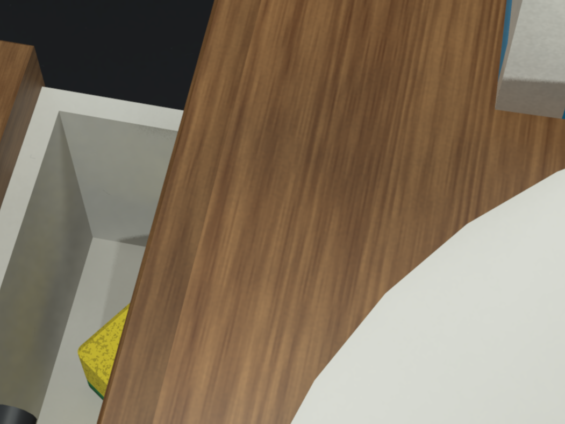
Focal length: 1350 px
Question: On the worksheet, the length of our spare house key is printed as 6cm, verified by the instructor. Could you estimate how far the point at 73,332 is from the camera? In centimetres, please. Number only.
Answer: 50

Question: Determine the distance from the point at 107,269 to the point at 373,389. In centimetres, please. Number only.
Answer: 31.6

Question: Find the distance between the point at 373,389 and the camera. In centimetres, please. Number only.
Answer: 20.7

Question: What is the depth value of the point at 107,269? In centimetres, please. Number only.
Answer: 51.3

